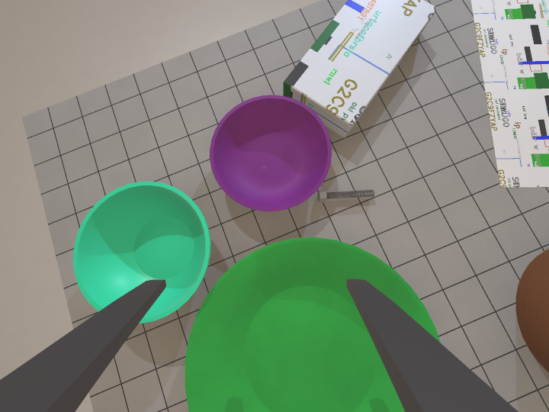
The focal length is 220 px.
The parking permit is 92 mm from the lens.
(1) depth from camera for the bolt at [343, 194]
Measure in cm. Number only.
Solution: 18
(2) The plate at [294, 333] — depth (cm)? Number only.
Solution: 16.9
